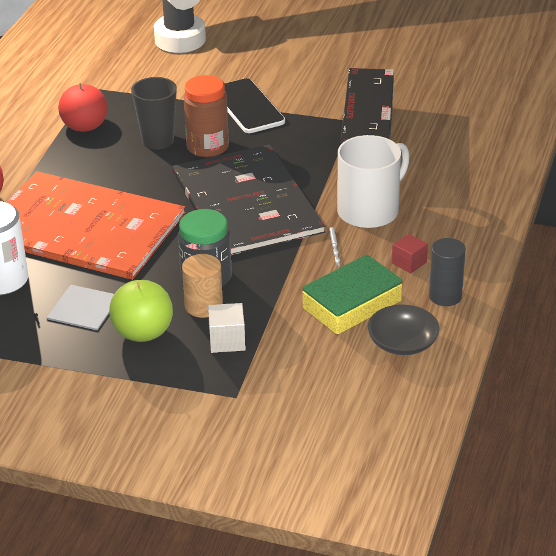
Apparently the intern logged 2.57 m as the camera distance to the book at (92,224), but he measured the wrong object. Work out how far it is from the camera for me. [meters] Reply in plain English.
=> Roughly 2.17 m from the viewpoint.
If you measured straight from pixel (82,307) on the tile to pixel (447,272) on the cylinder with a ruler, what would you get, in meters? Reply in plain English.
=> Around 0.49 m.
